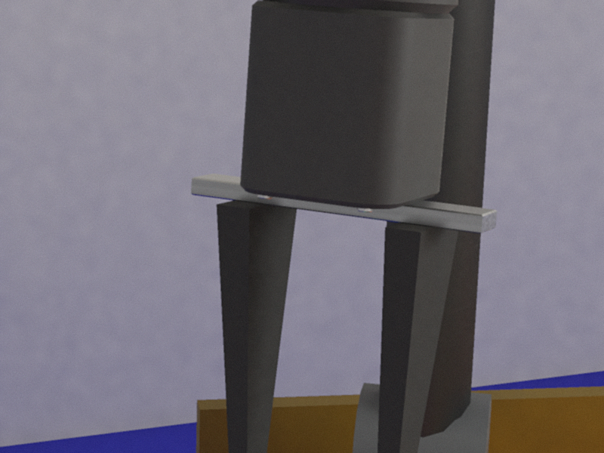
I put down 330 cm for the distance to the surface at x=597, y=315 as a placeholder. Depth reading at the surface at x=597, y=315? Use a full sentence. The depth of the surface at x=597, y=315 is 399.6 cm.
